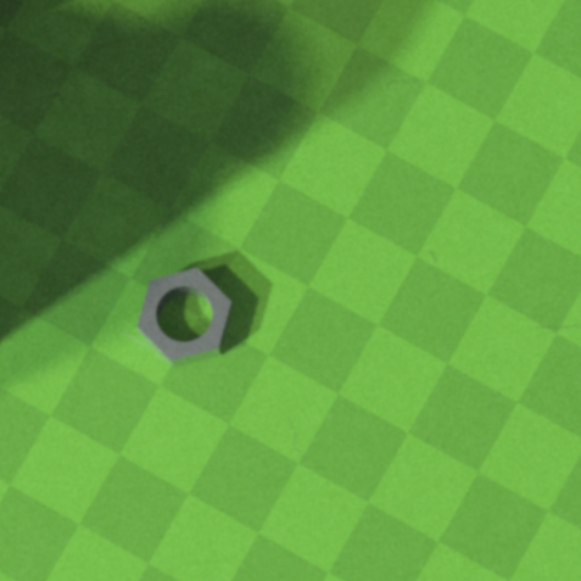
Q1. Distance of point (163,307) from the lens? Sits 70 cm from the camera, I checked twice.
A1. 70 cm

